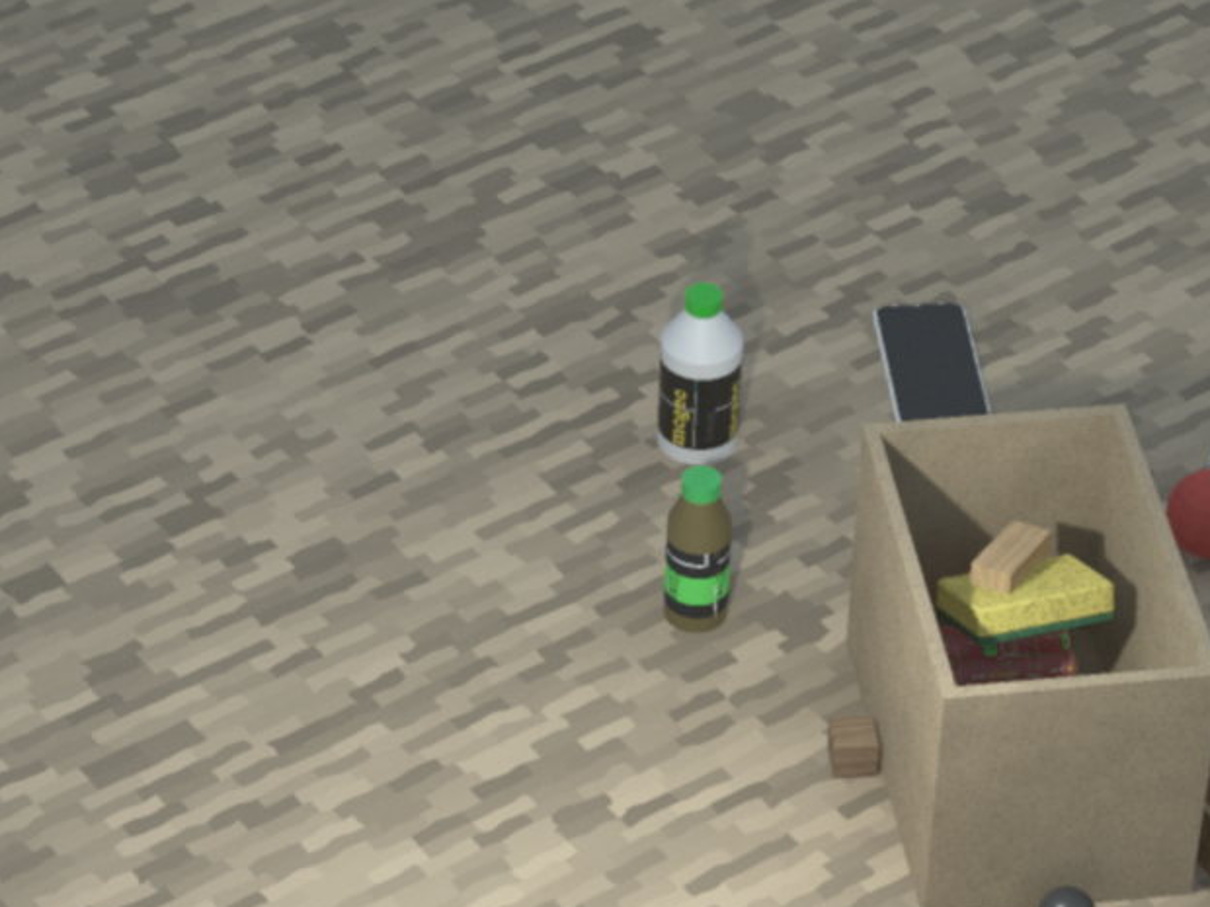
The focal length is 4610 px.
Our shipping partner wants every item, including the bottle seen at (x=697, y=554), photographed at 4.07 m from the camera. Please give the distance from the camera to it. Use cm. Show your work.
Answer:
True size: about 4.8 cm
Opposite edges: (665, 548), (728, 551)
Size in pixels = sqrt((728 - 665)^2 + (551 - 548)^2) = 63 px
Depth = focal length * true size / size in pixels = 4610 * 4.8 / 63 = 351.2 cm
